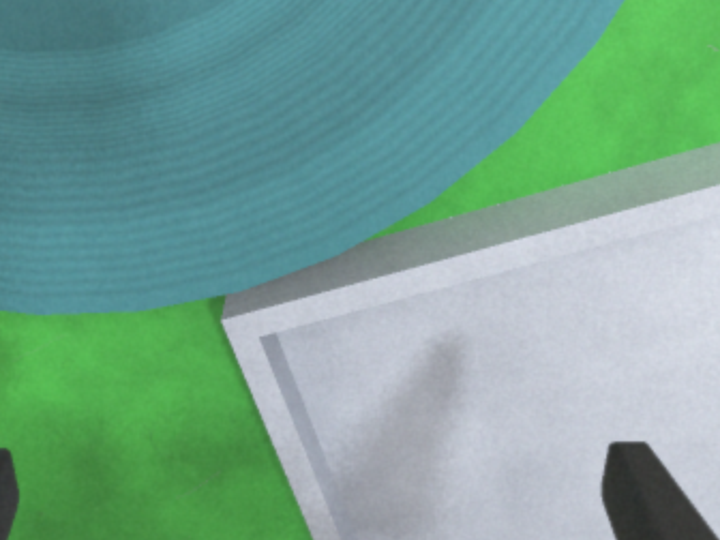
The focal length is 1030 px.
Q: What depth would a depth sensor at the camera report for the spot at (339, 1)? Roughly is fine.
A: 0.18 m.
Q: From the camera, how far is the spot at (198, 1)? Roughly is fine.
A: 0.18 m.
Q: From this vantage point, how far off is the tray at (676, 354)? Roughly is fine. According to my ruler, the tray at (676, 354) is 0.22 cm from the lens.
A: 0.22 cm can't be right. It looks like about 0.22 m.
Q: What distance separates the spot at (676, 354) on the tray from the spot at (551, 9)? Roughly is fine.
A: 0.08 m.
